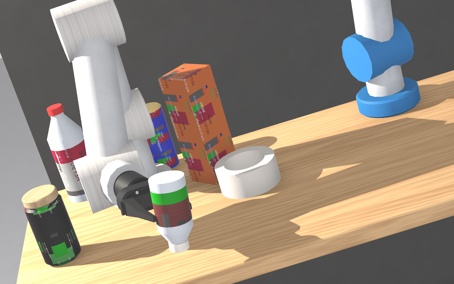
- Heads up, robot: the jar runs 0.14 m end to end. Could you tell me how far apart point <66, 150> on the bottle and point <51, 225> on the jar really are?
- Straight line: 0.25 m.
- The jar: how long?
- No need to estimate: it's 0.14 m.
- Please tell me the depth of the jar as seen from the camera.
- Depth: 1.57 m.
